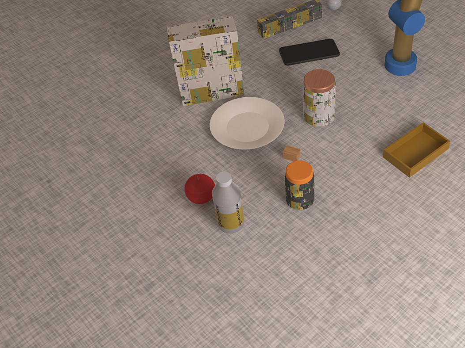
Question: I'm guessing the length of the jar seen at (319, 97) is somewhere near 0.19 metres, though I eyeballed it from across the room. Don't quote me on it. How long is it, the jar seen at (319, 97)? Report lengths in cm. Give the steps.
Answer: Distance from the camera: about 150.4 cm
Edges: (319, 69), (319, 126)
Size in the image = 126 - 69 = 57 px
Focal length: about 630 px
Physical size = distance from the camera * size in the image / focal length = 150.4 * 57 / 630 = 13.6 cm
